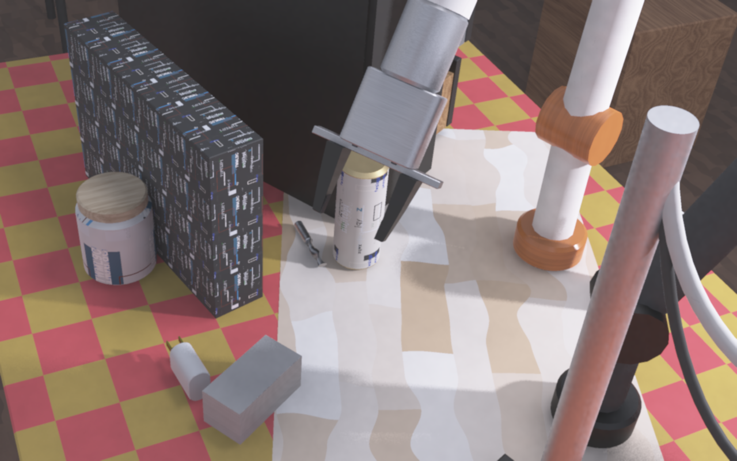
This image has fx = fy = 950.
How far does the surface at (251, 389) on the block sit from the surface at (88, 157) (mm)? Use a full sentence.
Taking depth into account, the surface at (251, 389) on the block and the surface at (88, 157) are 414 mm apart.
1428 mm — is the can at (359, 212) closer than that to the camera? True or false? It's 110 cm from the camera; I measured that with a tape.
True
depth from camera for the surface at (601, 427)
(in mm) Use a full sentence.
The surface at (601, 427) has a depth from the camera of 955 mm.
